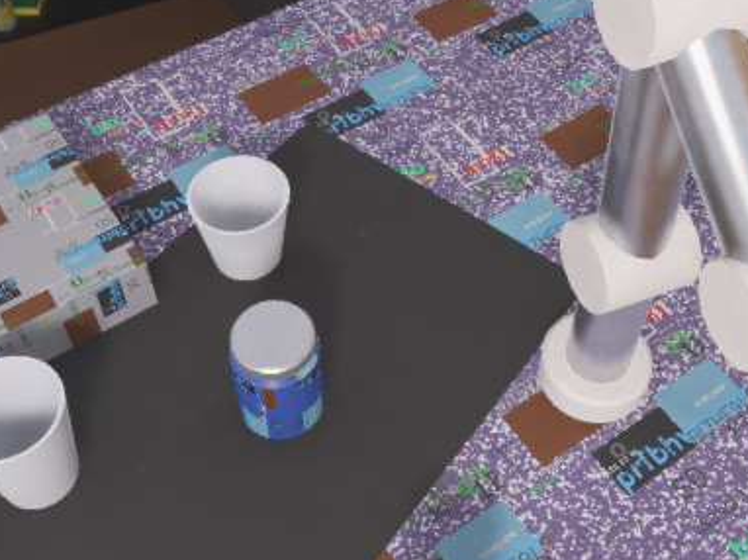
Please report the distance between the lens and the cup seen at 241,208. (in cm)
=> 97.2 cm.
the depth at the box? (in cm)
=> 89.6 cm.
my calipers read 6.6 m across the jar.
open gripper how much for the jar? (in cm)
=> I think there's been a mix-up: it looks like 6.6 cm, not 6.6 m.
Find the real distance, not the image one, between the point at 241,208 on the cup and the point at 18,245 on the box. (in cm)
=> 19.8 cm.
